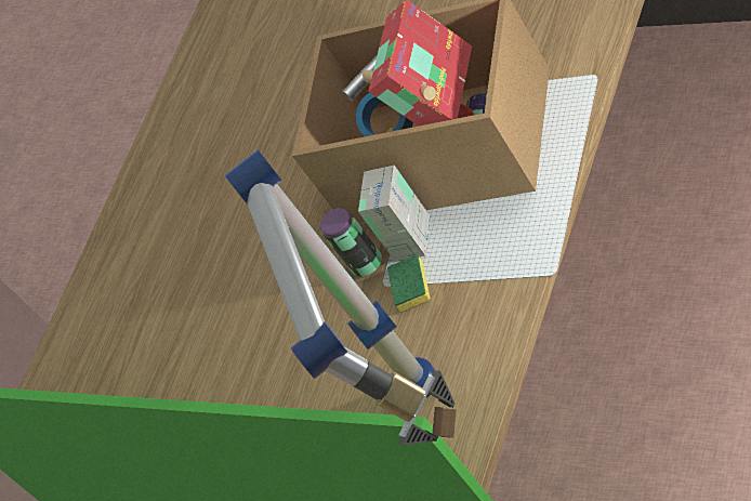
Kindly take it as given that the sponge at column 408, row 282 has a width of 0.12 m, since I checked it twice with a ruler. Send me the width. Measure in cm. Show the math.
True size ≈ 12.0 cm (as stated)
No estimate is needed, so the answer is 12.0 cm.
